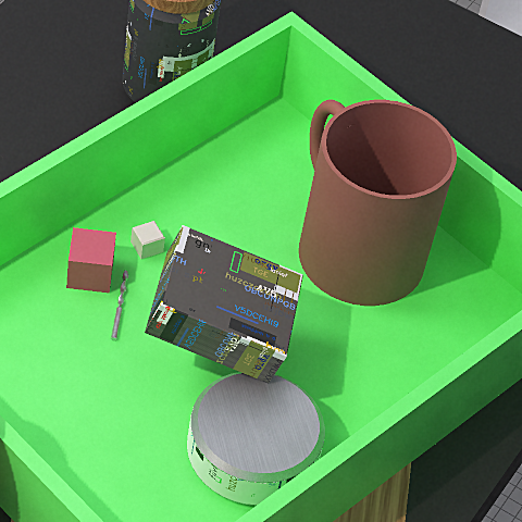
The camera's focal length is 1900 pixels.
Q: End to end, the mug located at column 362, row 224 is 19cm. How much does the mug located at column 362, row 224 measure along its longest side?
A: 19cm
